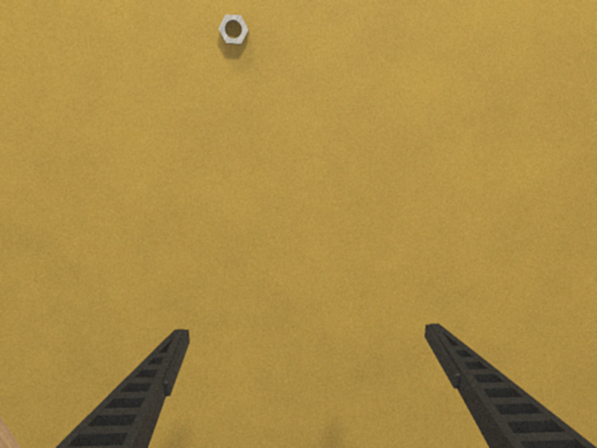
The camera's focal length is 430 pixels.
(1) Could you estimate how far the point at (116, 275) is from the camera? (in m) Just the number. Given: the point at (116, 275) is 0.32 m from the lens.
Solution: 0.32
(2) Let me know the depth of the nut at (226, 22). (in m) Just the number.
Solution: 0.263
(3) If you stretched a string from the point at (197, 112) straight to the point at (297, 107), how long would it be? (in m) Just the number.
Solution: 0.067
